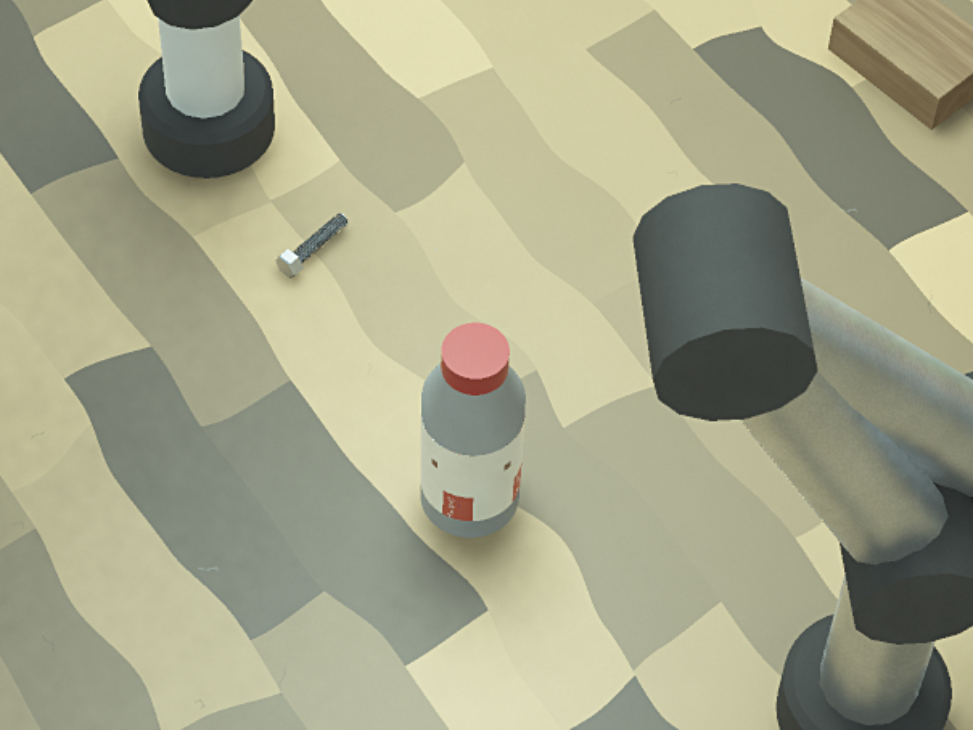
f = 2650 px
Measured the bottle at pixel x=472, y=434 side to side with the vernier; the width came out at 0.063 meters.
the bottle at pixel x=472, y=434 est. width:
0.063 meters
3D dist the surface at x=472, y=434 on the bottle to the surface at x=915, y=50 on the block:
0.519 meters
